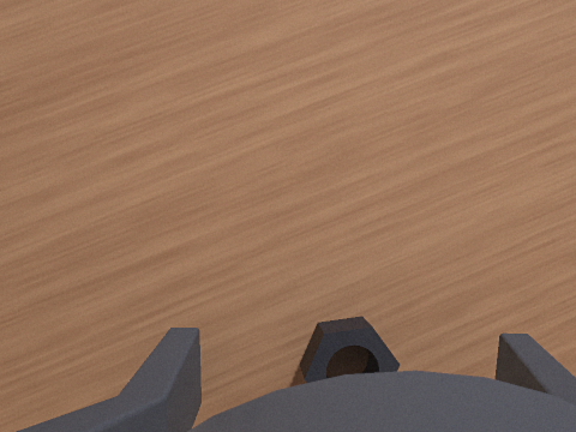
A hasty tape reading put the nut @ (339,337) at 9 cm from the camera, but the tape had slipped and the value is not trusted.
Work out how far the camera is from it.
11.5 cm.
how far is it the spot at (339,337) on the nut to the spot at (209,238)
3.8 cm.
